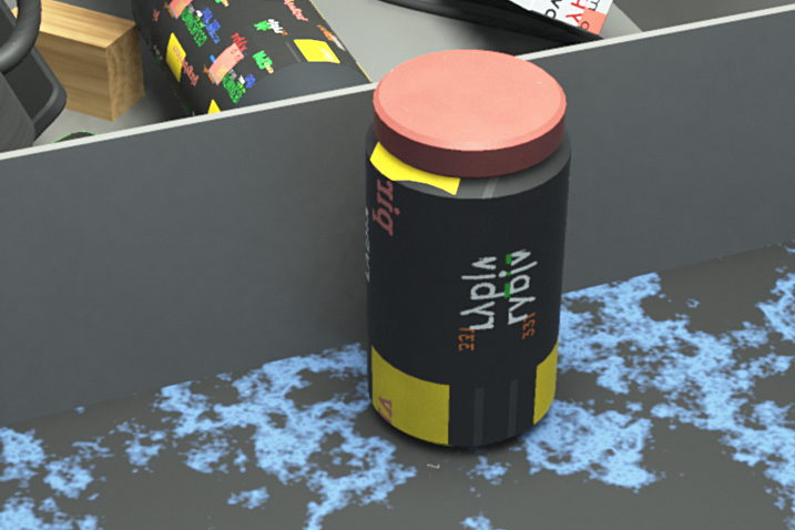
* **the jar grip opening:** 7.3 centimeters.
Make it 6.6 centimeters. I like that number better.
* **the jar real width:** 7.3 centimeters.
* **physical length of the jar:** 15.1 centimeters.
